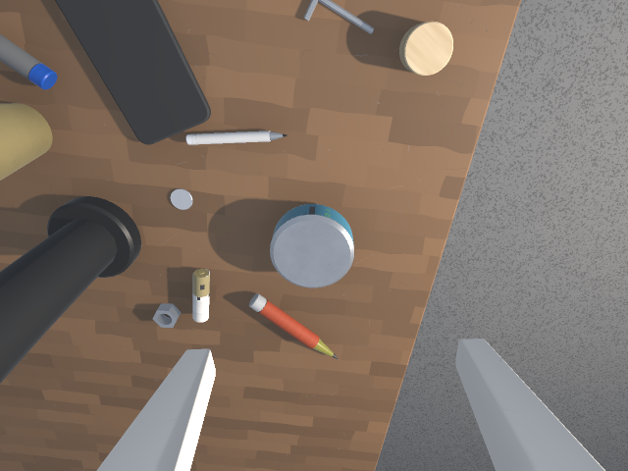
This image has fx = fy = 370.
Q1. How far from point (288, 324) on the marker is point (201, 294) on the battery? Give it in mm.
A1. About 106 mm

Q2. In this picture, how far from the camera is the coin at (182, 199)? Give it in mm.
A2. About 379 mm

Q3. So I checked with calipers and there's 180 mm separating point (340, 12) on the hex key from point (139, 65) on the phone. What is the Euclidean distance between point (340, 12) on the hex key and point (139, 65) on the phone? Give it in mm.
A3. 180 mm

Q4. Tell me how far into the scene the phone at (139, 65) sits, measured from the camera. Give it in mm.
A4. About 325 mm

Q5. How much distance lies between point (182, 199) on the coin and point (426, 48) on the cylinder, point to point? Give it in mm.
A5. About 273 mm

